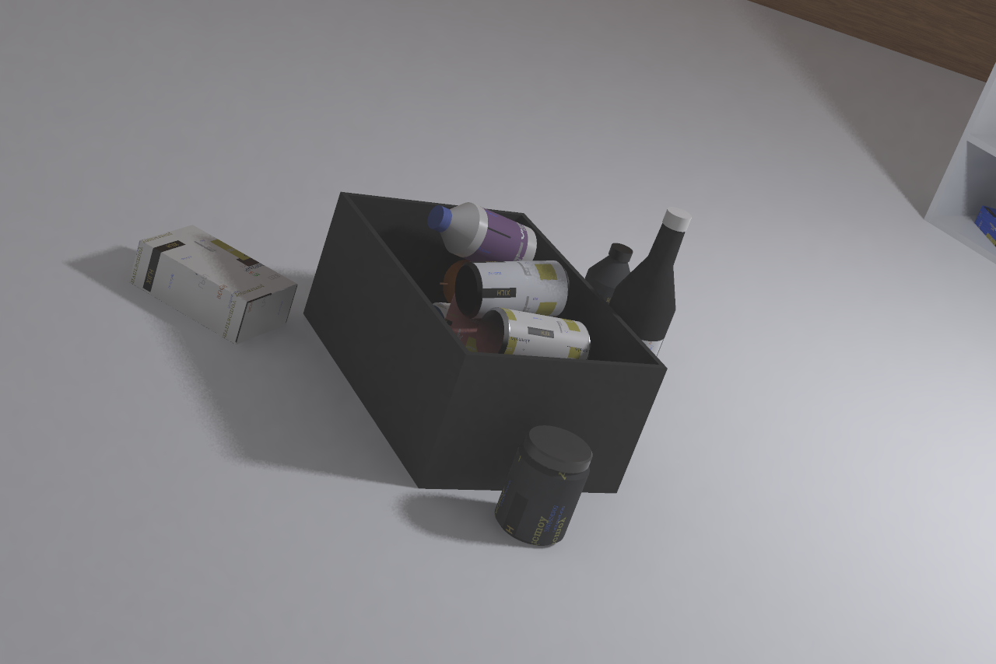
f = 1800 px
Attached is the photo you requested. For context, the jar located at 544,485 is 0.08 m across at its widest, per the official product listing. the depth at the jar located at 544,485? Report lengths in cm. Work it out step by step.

True size = 8.0 cm (as stated)
Endpoints: (509, 472), (578, 499)
Apparent size = sqrt((578 - 509)^2 + (499 - 472)^2) = 74 px
Distance from the camera = focal length * true size / apparent size = 1800 * 8.0 / 74 = 194.6 cm
